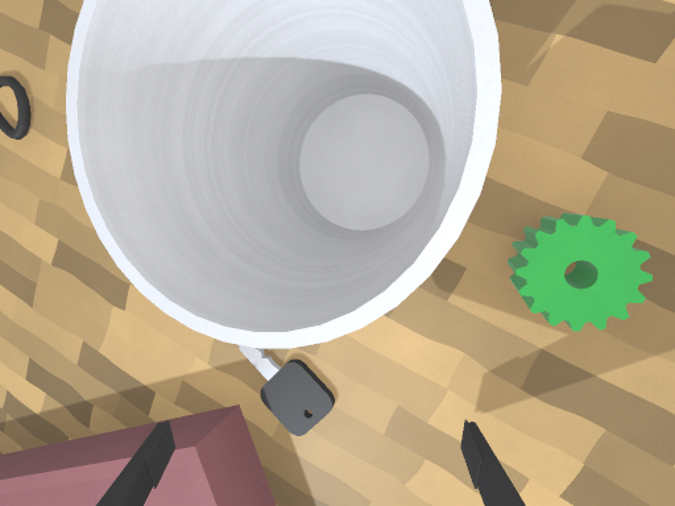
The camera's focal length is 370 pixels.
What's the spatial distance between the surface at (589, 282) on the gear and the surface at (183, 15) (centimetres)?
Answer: Estimated: 12.4 centimeters.
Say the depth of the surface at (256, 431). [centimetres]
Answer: The surface at (256, 431) sits about 17.2 centimeters away.
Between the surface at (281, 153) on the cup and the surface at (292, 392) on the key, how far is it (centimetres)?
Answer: roughly 9.9 centimeters
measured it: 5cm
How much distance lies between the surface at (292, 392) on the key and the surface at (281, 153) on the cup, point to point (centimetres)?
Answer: It's 5 centimeters.
